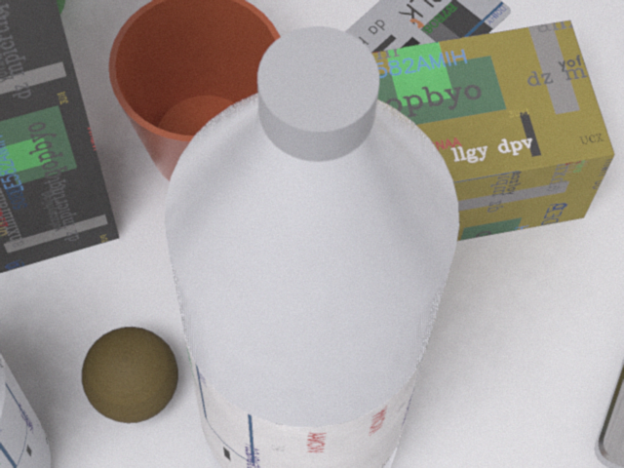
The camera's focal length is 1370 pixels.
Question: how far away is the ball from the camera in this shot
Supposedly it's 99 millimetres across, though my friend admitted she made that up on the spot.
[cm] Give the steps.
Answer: Physical size ≈ 4.2 cm
Edges: (81, 374), (177, 374)
Size in pixels = 177 − 81 = 96 px
Depth = focal length × physical size / size in pixels = 1370 × 4.2 / 96 = 59.9 cm
